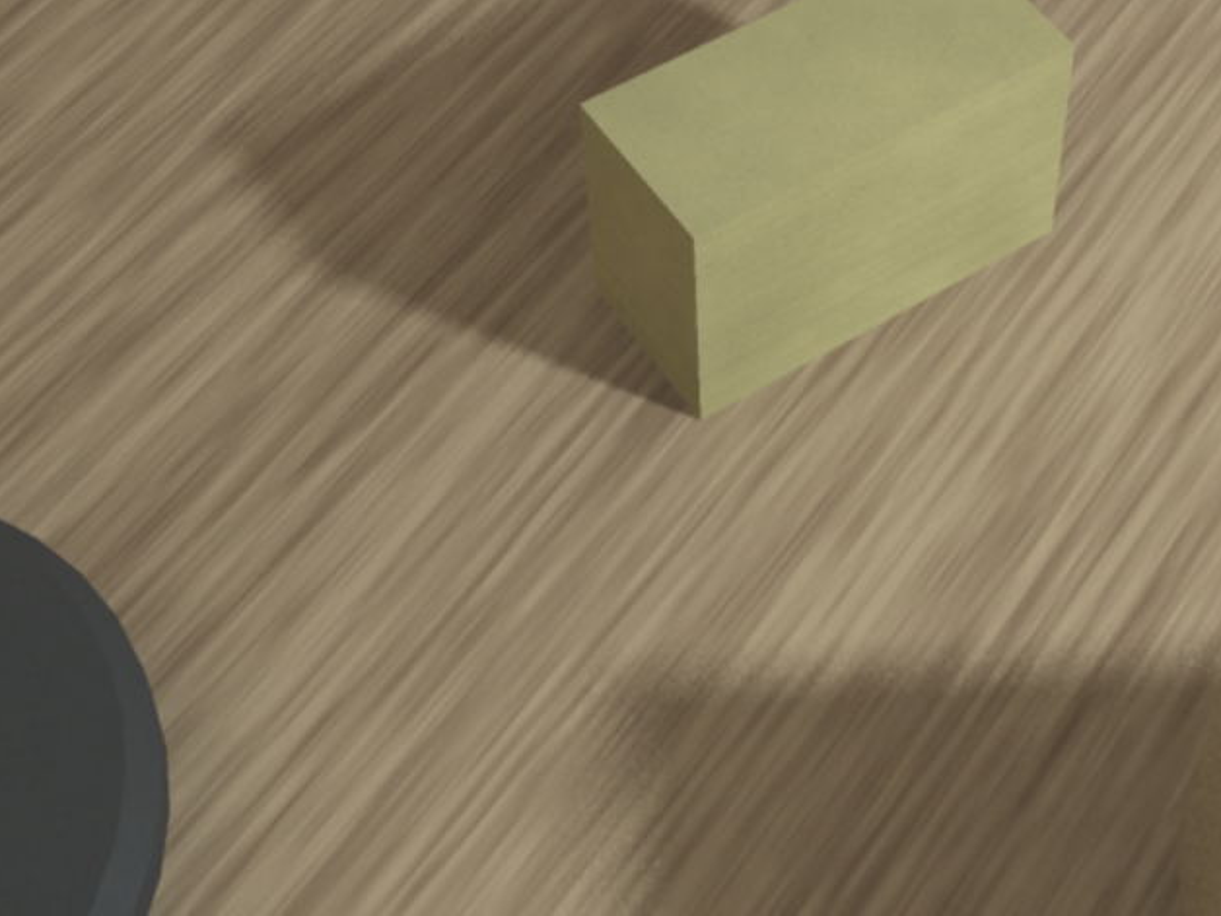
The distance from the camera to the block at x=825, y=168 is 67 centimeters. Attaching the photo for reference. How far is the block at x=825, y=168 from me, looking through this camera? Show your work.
Depth: about 67.0 cm (as stated)
No estimate is needed, so the answer is 67.0 cm.
